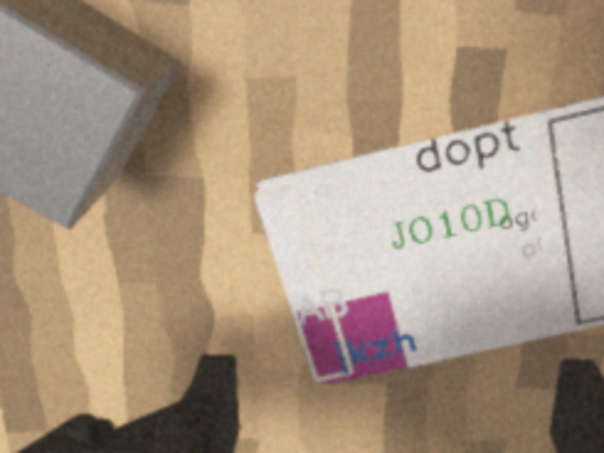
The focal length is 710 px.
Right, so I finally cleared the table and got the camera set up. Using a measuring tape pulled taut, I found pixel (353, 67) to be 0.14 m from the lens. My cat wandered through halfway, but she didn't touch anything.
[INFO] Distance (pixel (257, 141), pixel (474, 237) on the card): 0.05 m
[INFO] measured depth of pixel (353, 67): 0.14 m
